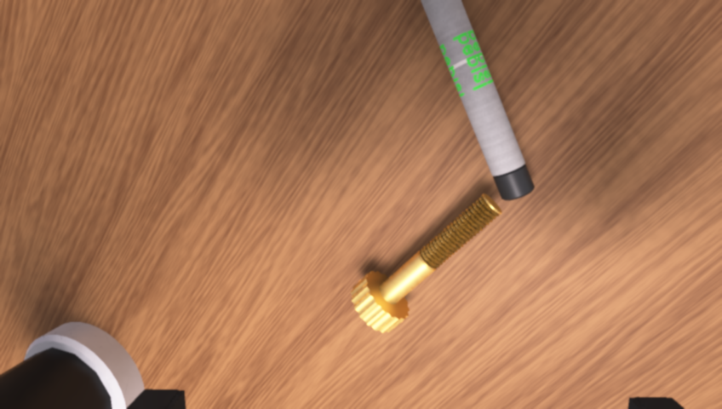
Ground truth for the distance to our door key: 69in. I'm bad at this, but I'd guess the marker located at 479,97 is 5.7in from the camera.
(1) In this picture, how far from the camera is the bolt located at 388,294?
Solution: approximately 8.2in
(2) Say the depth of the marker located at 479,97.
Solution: approximately 7in
